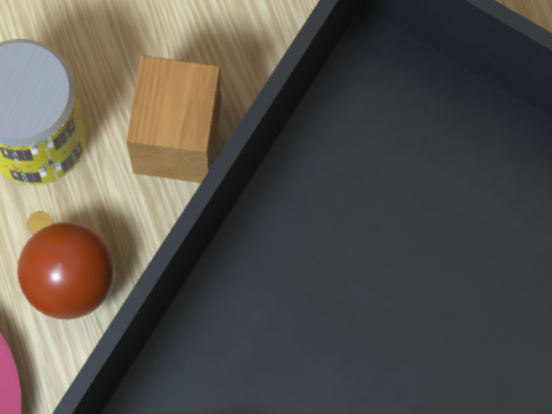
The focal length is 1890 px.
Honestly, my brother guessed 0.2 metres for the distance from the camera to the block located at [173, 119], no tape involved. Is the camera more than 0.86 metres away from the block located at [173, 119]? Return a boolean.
True
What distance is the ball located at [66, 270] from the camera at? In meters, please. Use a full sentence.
Relative to the camera, the ball located at [66, 270] sits at a depth of 1.26 metres.
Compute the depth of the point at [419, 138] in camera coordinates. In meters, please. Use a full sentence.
Measured from the camera, the point at [419, 138] is 1.35 metres away.
